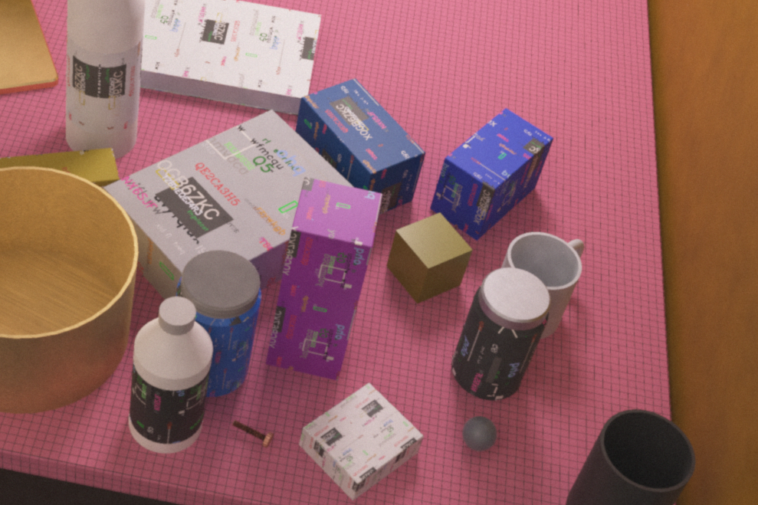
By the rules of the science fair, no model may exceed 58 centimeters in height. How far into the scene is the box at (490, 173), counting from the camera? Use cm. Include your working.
True span ≈ 13.7 cm
Edge pixels: (443, 215), (538, 128)
Apparent span = √((538 - 443)² + (215 - 128)²) = 129 px
Focal length ≈ 1370 px
Depth = focal length · true span / apparent span = 1370 · 13.7 / 129 = 145.5 cm
